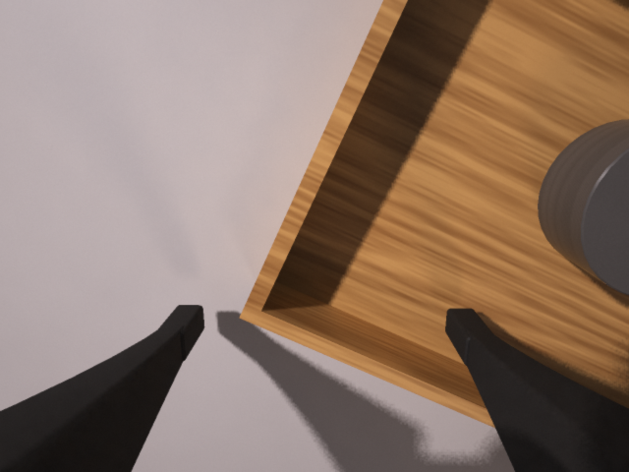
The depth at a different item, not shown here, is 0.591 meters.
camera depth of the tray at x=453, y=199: 0.132 meters
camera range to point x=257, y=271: 0.147 meters
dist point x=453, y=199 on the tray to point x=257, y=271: 0.072 meters
